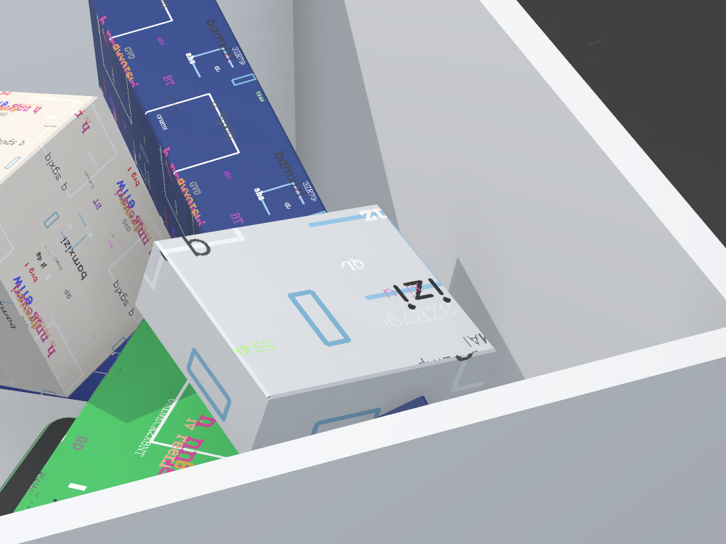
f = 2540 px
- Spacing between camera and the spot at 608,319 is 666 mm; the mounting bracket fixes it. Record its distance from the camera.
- That's given as 666 mm.
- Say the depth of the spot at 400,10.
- 765 mm from the camera.
